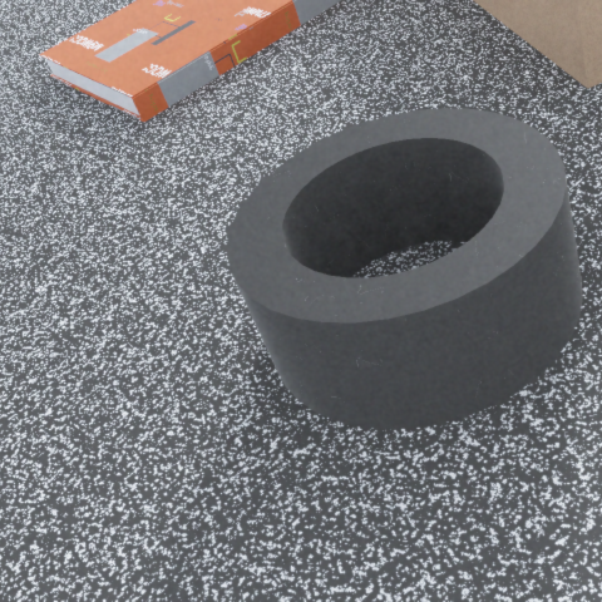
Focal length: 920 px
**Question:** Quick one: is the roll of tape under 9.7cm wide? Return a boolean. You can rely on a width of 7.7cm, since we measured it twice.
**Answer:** true

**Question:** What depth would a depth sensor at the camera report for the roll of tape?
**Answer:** 19cm

